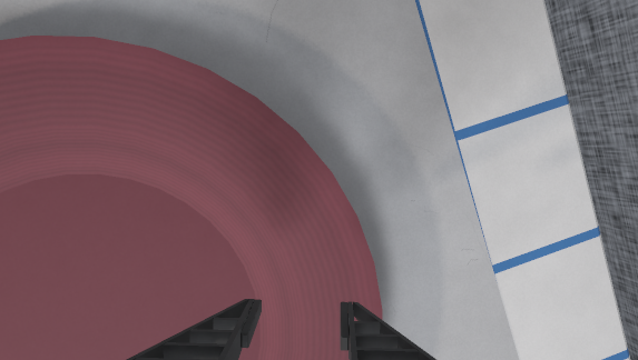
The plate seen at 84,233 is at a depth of 20.1 centimeters.
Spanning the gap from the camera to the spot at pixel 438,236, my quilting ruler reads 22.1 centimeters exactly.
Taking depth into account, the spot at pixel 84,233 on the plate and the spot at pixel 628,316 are 78.9 centimeters apart.
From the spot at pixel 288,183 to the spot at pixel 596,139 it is 63.8 centimeters.
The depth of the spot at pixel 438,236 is 22.1 centimeters.
